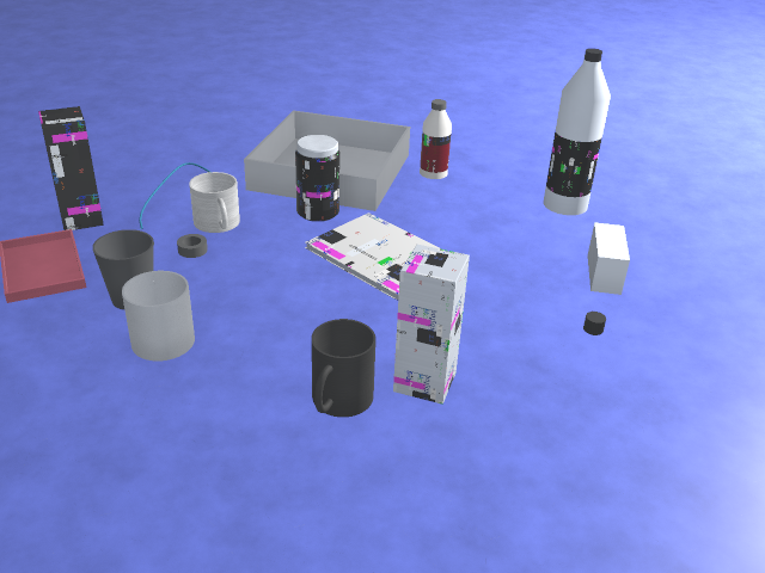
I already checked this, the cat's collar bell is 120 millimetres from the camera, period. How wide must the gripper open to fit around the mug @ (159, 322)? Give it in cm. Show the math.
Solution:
Distance from the camera ≈ 112.3 cm
Edges: (127, 320), (191, 311)
Apparent span = sqrt((191 - 127)^2 + (320 - 311)^2) = 65 px
Focal length ≈ 790 px
Real span = distance from the camera * apparent span / focal length = 112.3 * 65 / 790 = 9.2 cm
